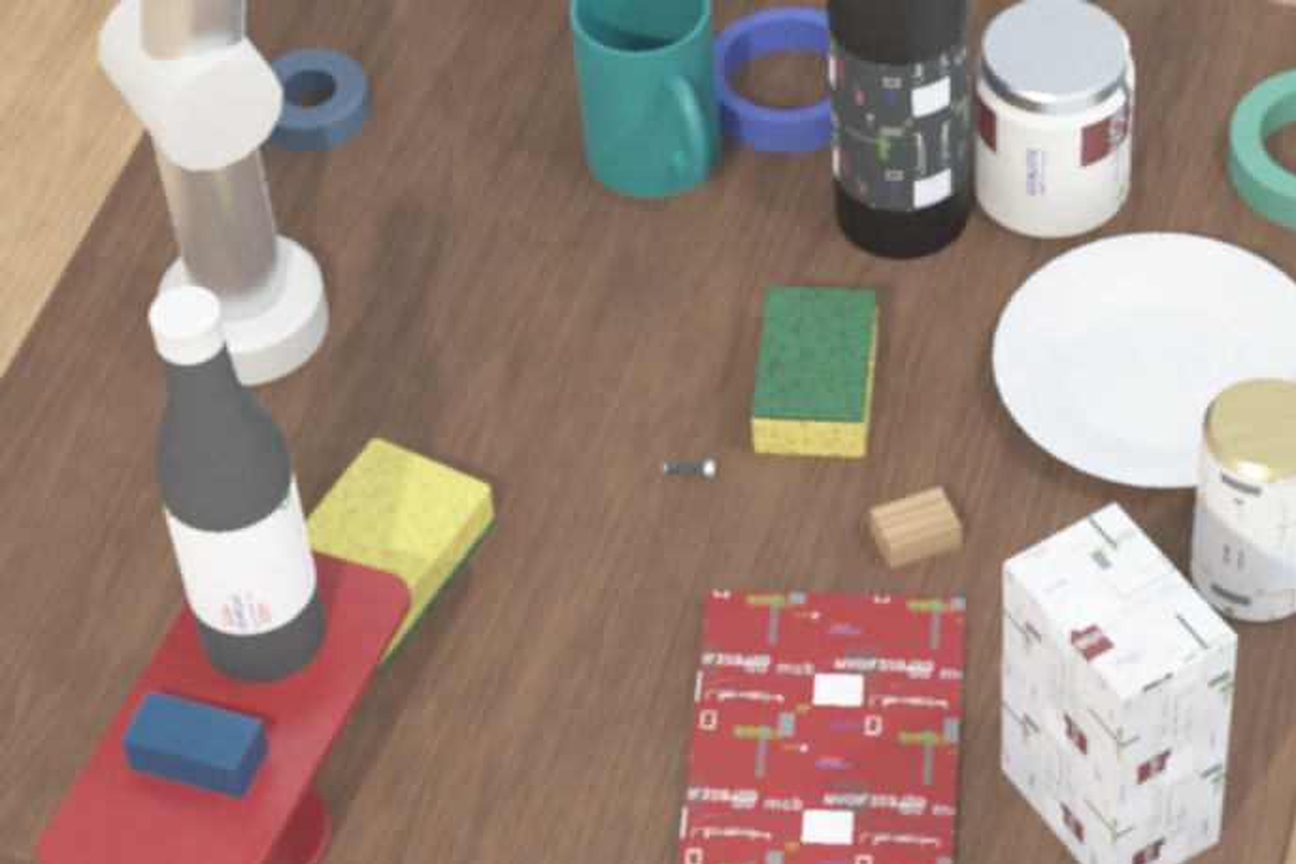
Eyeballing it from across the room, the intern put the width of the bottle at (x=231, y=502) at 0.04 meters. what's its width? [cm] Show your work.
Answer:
Depth: about 164.2 cm
Endpoints: (162, 501), (292, 468)
Apparent span = sqrt((292 - 162)^2 + (501 - 468)^2) = 134 px
Focal length: about 3640 px
Physical span = depth * apparent span / focal length = 164.2 * 134 / 3640 = 6.0 cm
